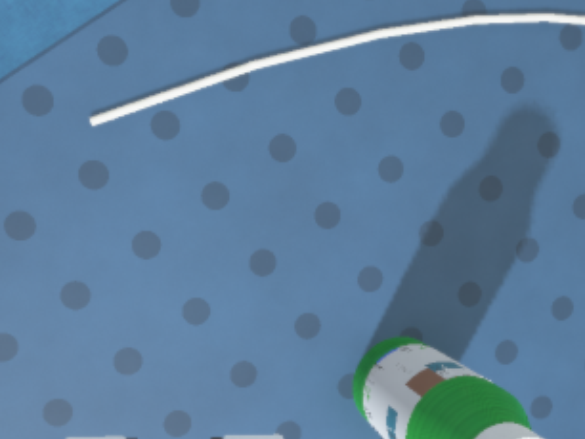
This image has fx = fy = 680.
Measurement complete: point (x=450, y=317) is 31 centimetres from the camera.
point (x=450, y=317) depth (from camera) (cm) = 31
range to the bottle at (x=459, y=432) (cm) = 22
